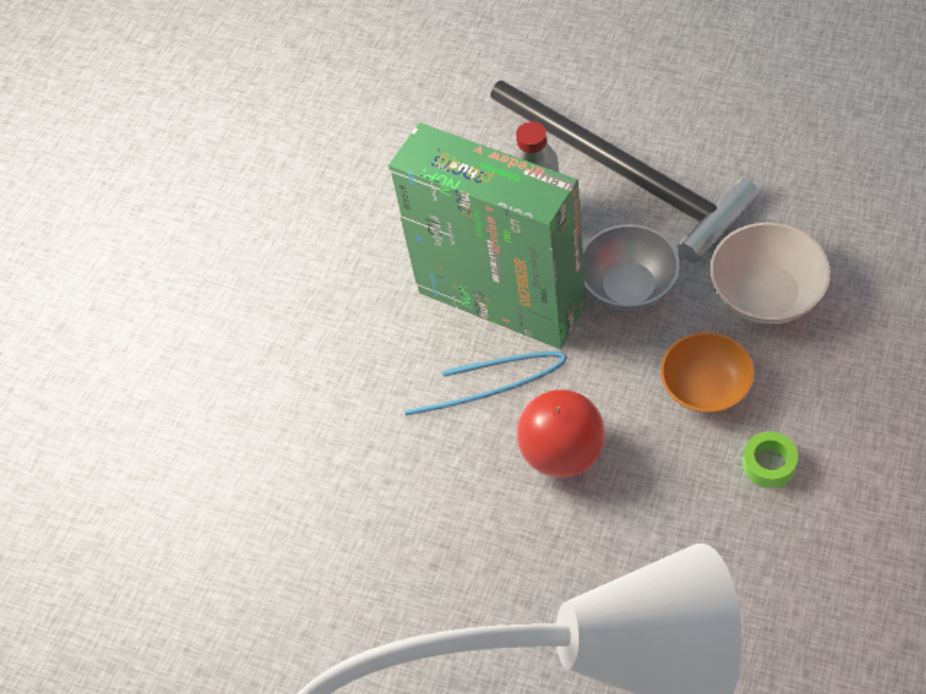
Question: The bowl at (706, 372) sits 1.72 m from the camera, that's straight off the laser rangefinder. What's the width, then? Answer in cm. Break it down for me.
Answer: Depth: about 172.0 cm (given)
Opposite edges: (661, 373), (753, 373)
Apparent size = 753 - 661 = 92 px
Focal length: about 1400 px
Real size = depth * apparent size / focal length = 172.0 * 92 / 1400 = 11.3 cm
